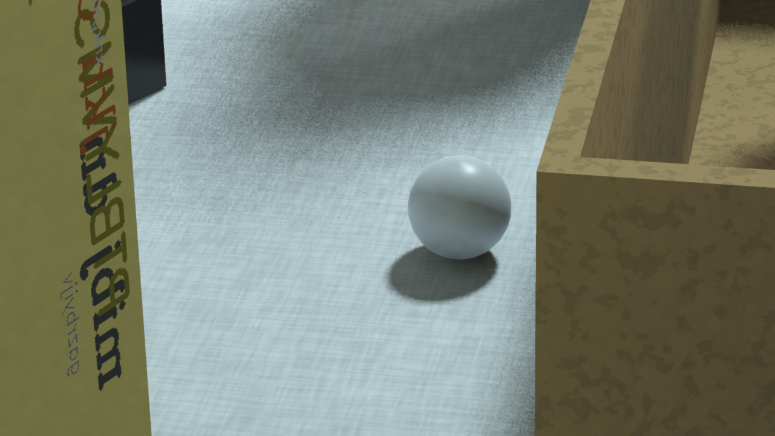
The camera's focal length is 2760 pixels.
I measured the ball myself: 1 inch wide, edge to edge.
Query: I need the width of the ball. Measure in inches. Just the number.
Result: 1
